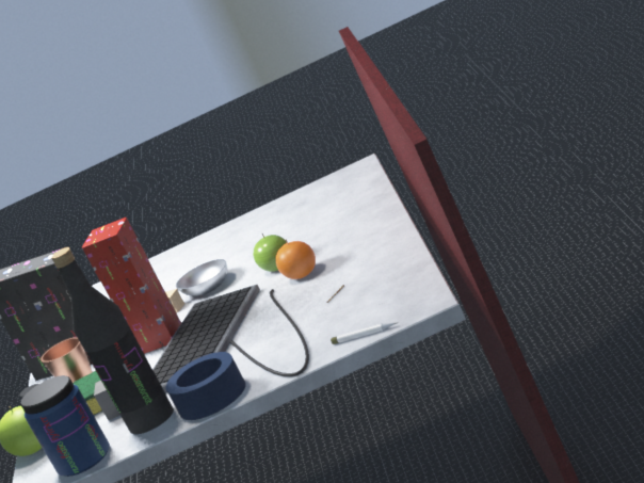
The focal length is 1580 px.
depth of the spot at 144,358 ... 238 centimeters
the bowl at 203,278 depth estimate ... 287 centimeters
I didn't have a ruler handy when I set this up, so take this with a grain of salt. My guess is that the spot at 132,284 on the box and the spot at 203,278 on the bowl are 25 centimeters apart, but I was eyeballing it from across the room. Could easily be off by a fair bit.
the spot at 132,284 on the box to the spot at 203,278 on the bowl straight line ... 26 centimeters
